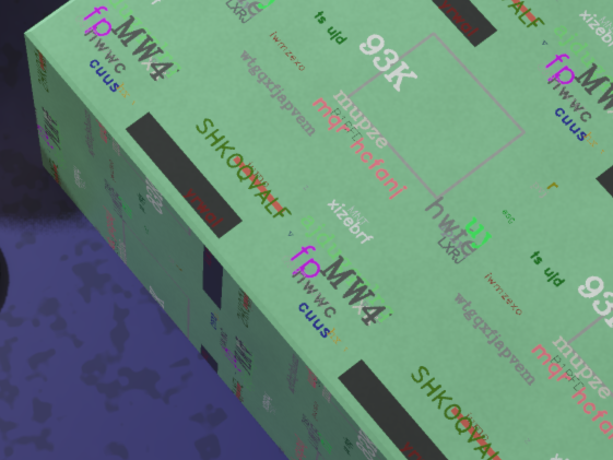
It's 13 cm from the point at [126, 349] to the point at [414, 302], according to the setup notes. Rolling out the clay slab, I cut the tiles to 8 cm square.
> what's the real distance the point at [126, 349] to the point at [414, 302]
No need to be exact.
The direct distance between the point at [126, 349] and the point at [414, 302] works out to 13 cm.
